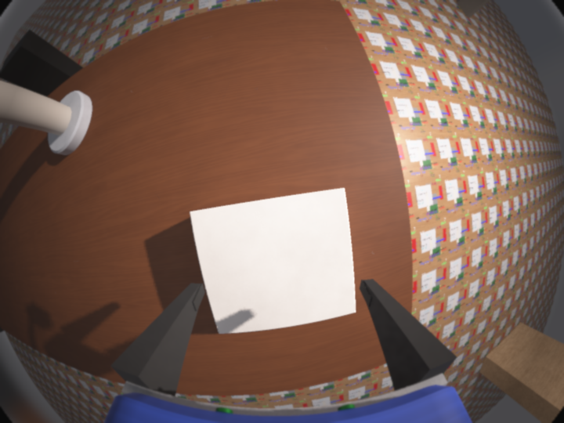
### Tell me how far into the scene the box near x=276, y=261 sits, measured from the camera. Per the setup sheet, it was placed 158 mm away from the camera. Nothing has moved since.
158 mm

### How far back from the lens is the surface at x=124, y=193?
187 mm

